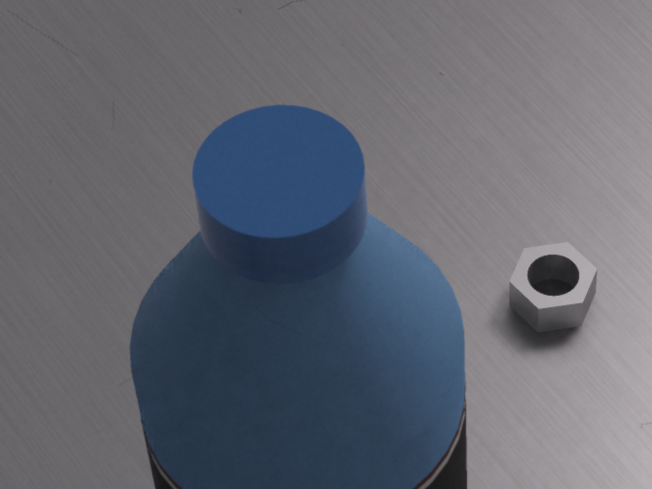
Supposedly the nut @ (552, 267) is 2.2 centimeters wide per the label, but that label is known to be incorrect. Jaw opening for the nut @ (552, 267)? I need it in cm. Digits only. 2.1
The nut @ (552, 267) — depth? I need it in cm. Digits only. 61.5
